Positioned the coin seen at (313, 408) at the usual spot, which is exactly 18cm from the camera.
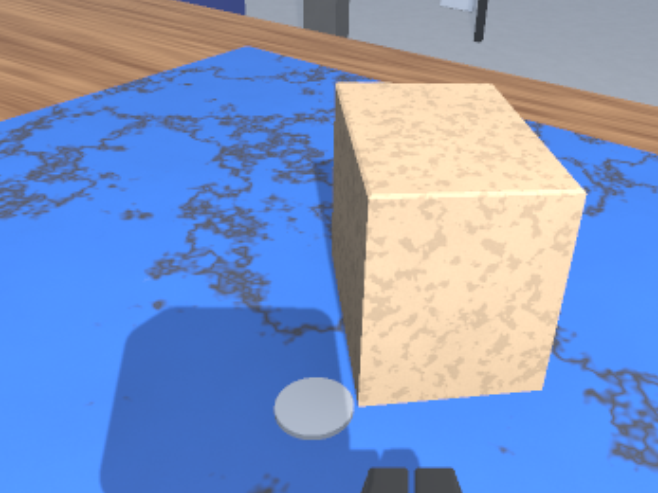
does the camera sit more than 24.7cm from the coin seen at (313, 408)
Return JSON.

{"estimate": false}

